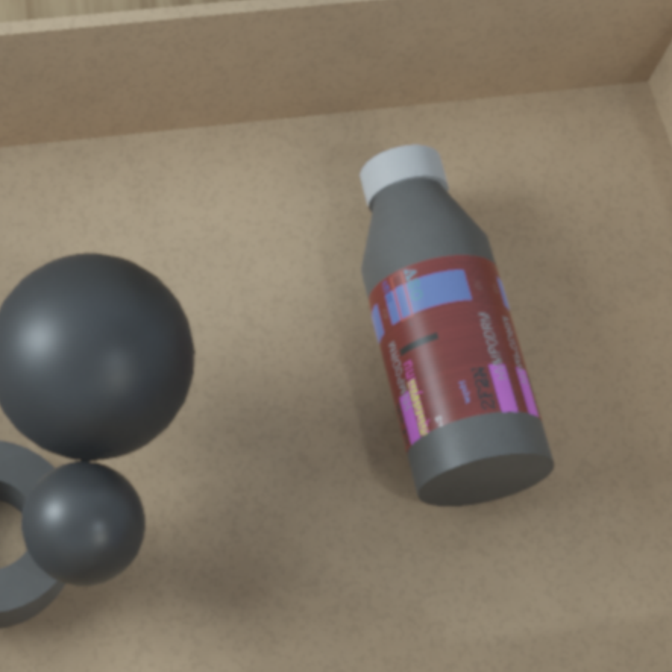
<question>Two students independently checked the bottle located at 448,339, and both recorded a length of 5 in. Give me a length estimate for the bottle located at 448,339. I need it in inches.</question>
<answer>5 in</answer>
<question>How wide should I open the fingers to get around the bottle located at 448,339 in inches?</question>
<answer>2 in</answer>
